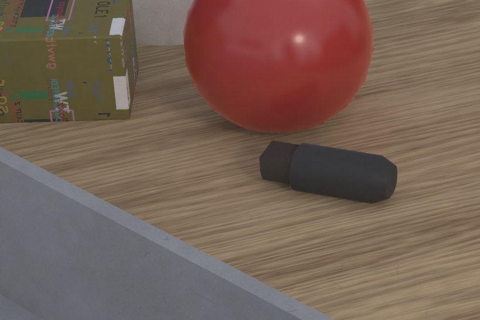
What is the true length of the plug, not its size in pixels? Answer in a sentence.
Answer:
The true length of the plug, not its pixel size, is 5.4 cm.
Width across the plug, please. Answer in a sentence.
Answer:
The plug has a width of 1.9 cm.
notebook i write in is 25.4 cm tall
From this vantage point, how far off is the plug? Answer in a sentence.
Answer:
Relative to the camera, the plug sits at a depth of 63.1 cm.
